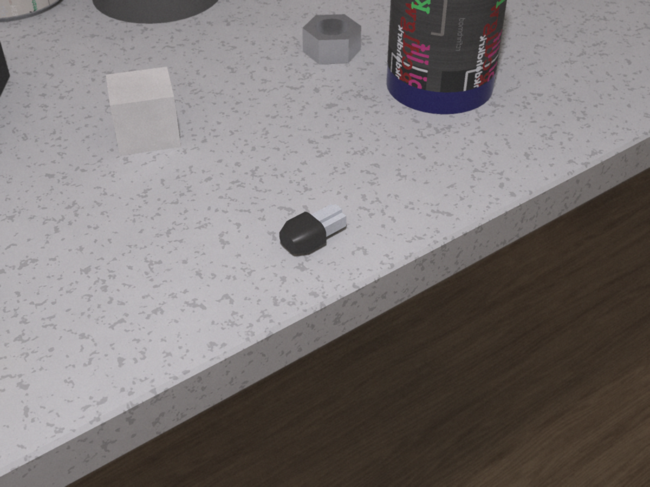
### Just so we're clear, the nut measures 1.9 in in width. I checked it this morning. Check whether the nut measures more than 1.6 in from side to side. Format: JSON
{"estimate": true}

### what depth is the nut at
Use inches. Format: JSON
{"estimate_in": 28.4}

